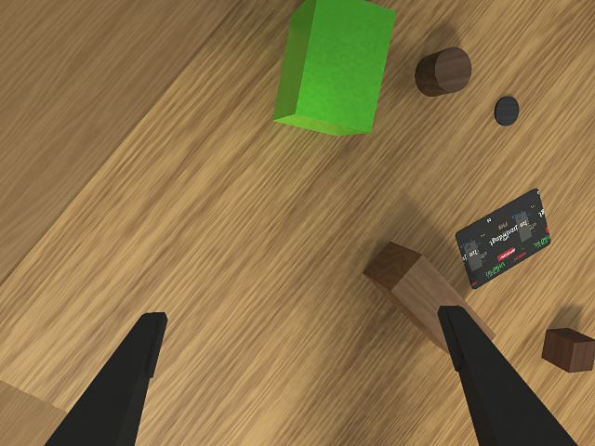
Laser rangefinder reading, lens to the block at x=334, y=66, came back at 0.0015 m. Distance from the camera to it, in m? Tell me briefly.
0.0015 m can't be right. It looks like about 0.217 m.

